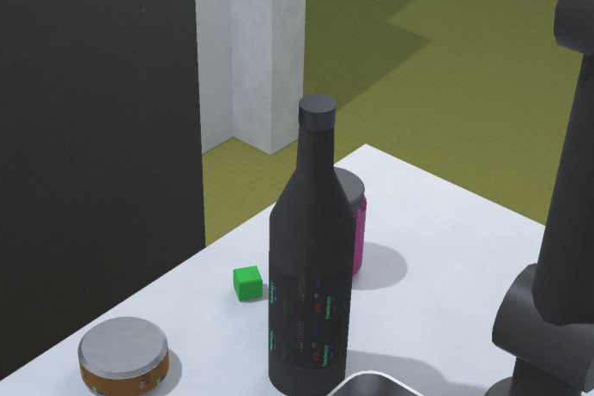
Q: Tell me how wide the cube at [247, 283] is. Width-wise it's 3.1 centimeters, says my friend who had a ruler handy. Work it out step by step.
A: Physical span = 3.1 cm, as given
There's nothing to calculate: the width is 3.1 cm.
